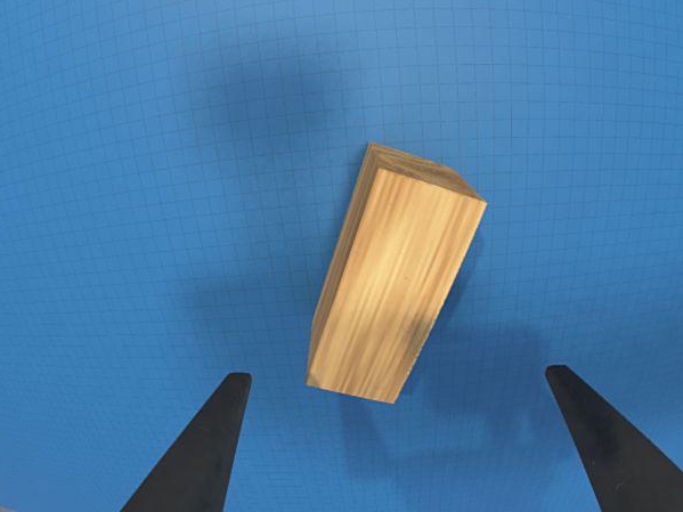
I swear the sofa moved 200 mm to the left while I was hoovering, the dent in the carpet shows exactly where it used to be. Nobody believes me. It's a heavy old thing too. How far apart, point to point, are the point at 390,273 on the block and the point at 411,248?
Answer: Around 12 mm, point to point.
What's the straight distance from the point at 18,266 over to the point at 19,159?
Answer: Around 71 mm, point to point.
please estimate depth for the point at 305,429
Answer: Close to 269 mm.
